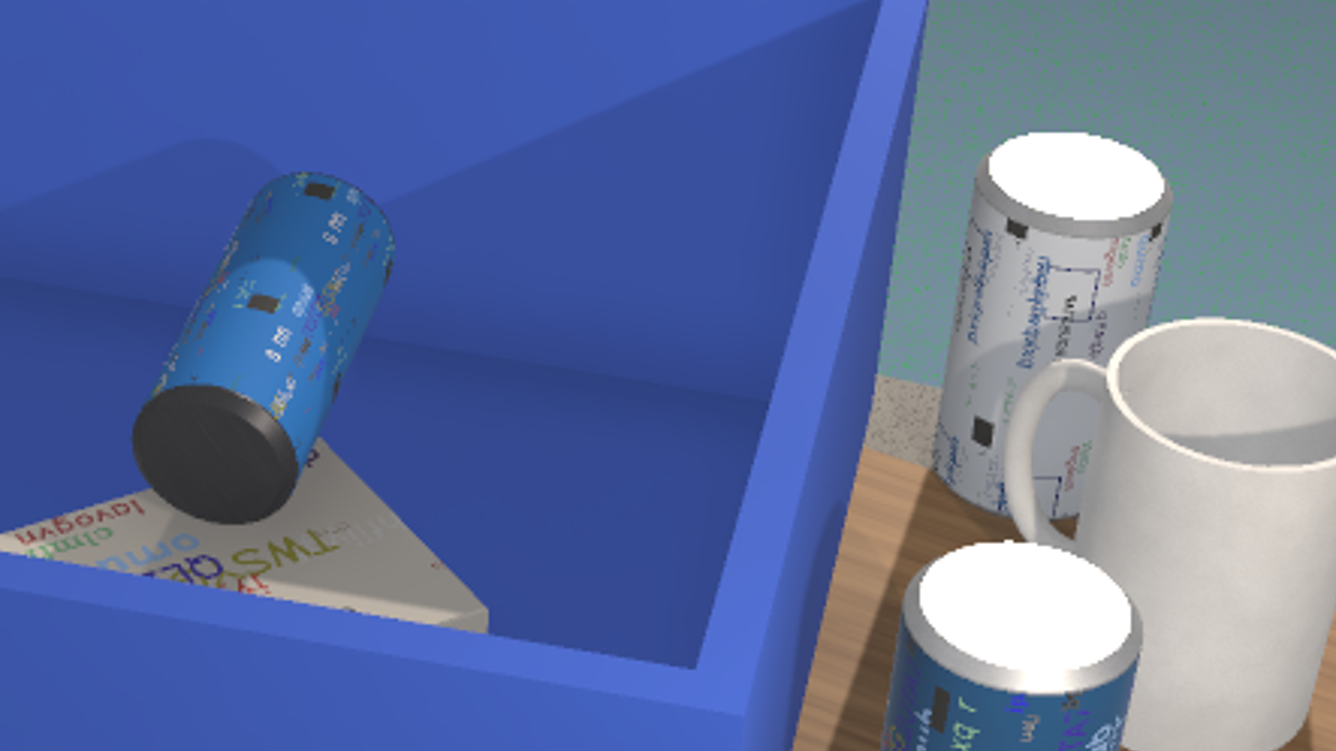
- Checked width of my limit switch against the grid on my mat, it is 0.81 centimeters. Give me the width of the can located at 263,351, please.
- Around 5.1 centimeters
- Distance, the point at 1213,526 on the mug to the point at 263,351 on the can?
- Around 29.6 centimeters
